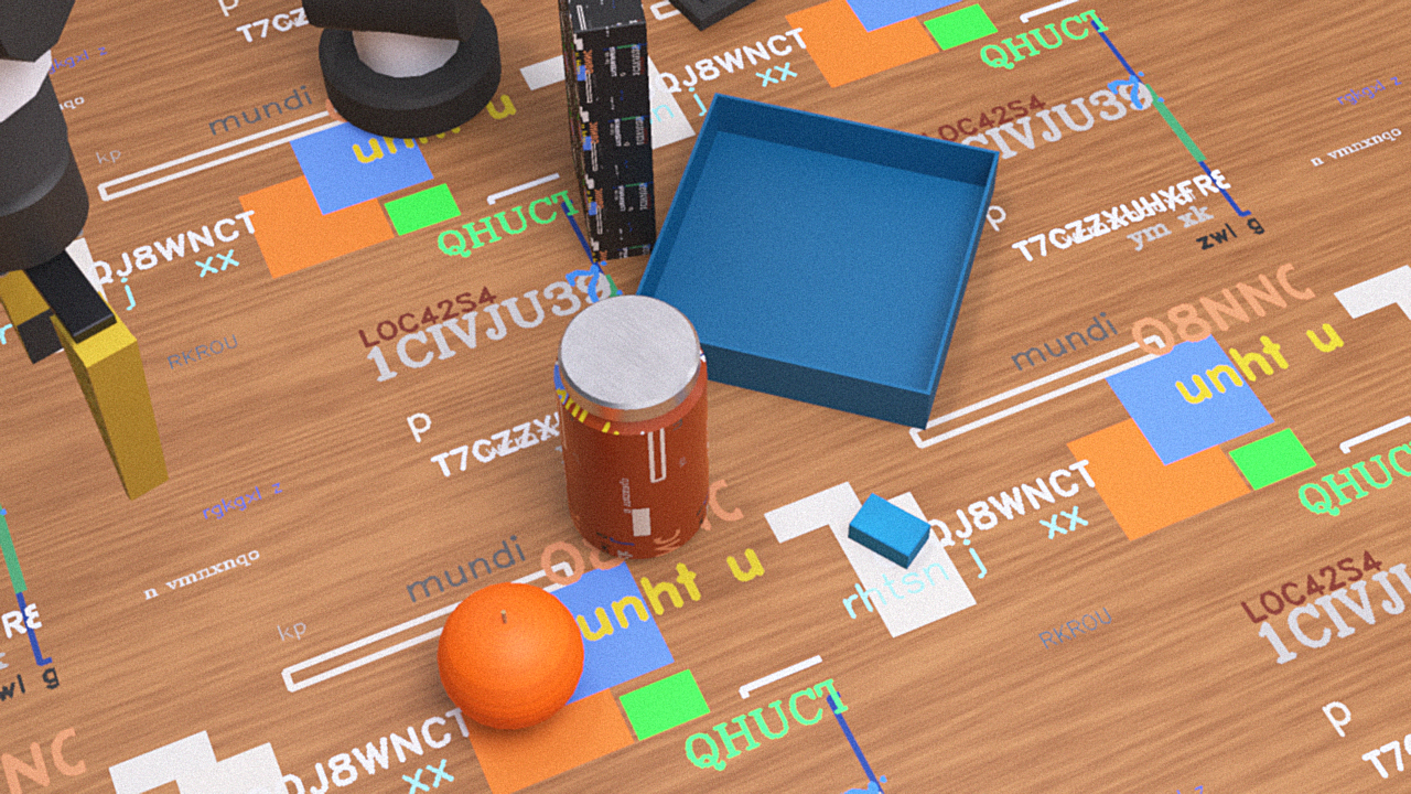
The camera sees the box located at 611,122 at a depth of 124.6 cm.
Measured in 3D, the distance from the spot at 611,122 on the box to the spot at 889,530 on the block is 27.8 cm.
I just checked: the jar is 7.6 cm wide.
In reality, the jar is 7.6 cm wide.
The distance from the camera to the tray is 134.2 cm.
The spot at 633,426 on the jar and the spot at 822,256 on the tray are 27 cm apart.
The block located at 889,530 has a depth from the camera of 121.3 cm.
